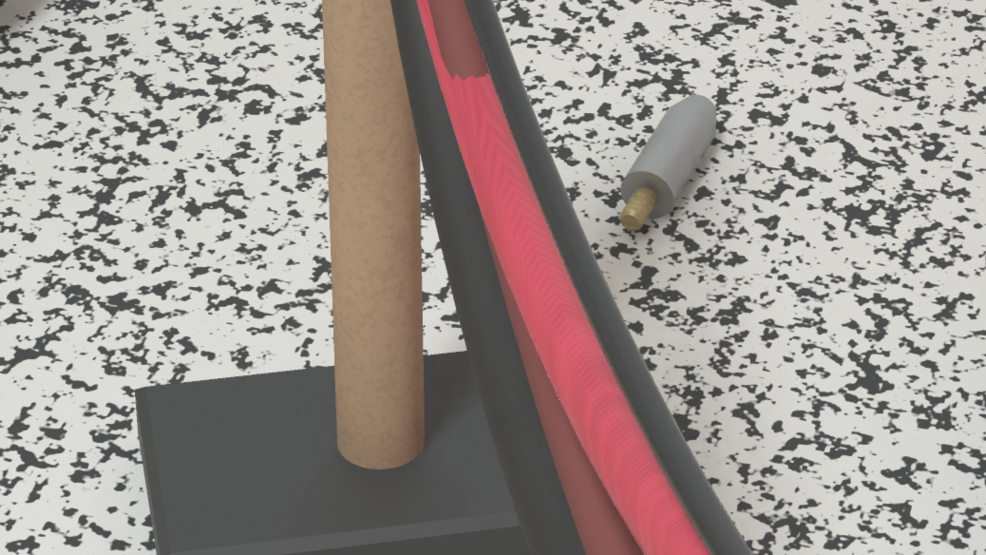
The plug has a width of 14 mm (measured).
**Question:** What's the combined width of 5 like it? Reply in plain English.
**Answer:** Going by the figure you gave, it's 70 mm.

